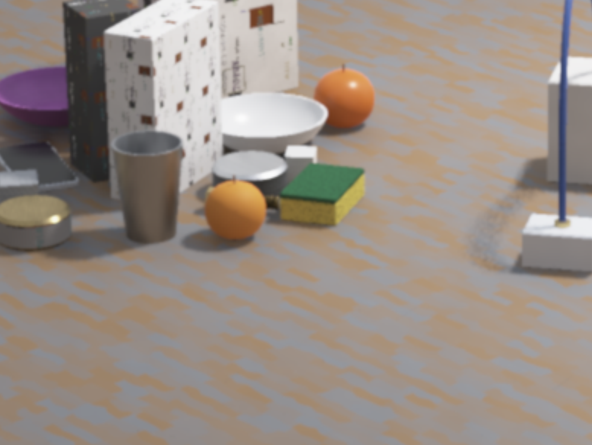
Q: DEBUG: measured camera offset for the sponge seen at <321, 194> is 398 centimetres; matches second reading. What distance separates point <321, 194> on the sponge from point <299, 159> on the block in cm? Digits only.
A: 14
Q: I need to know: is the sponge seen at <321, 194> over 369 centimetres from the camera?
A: Yes
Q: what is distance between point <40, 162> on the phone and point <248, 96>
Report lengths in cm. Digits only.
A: 32
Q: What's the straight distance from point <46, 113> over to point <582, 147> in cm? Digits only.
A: 74
